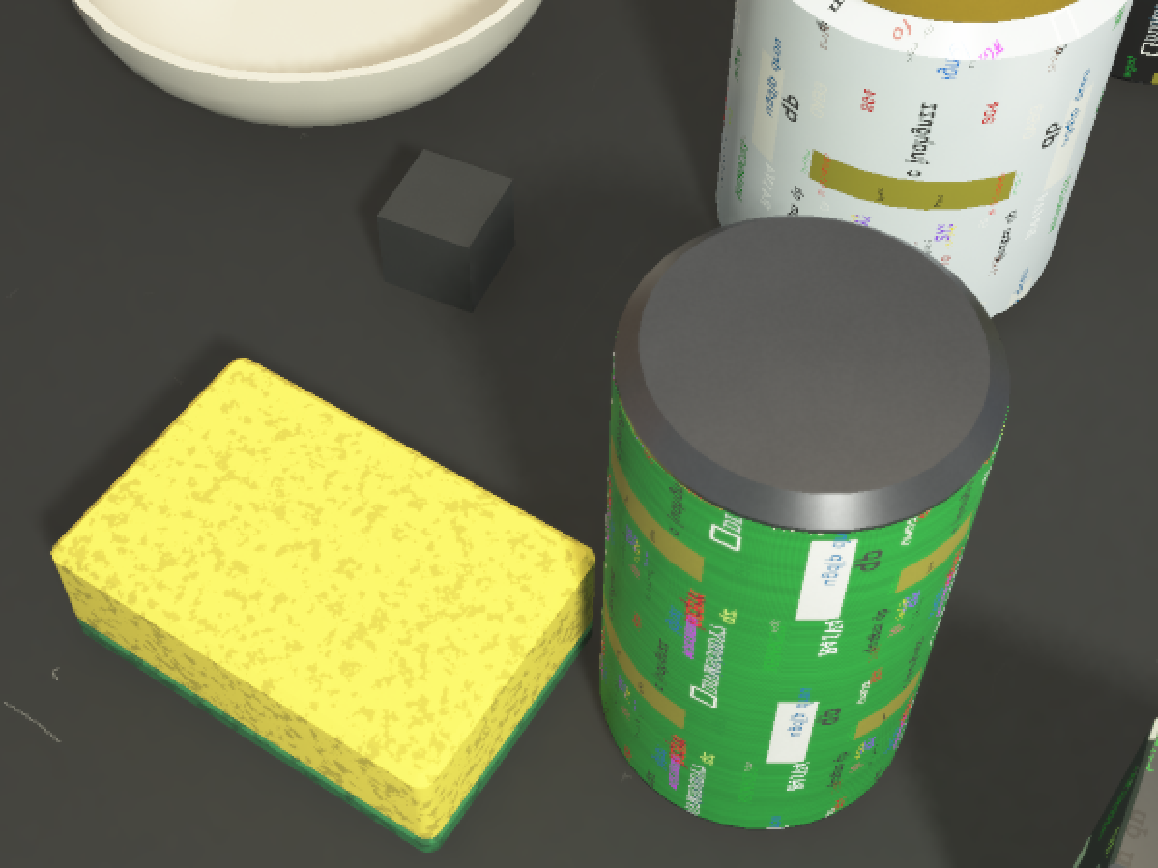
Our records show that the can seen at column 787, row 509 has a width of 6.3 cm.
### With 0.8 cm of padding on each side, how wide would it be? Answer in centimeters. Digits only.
7.9

